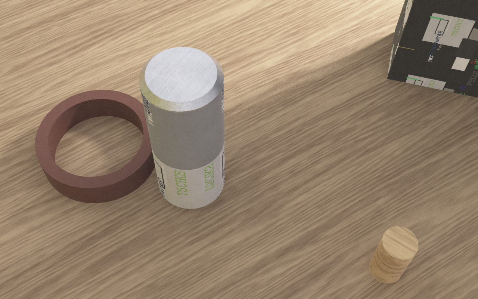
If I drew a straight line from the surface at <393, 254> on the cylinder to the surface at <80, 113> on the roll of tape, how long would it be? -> 27.9 centimeters.
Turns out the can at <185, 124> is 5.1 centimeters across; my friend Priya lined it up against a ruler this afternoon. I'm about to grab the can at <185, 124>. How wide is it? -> 5.1 centimeters.
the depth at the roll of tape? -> 50.2 centimeters.
